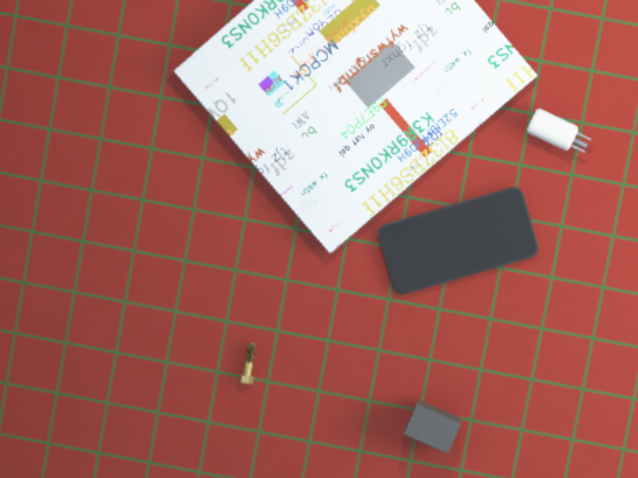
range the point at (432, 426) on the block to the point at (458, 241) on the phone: 0.18 metres.
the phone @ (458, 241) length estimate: 0.15 metres.
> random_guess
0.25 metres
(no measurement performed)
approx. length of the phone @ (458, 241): 0.15 metres.
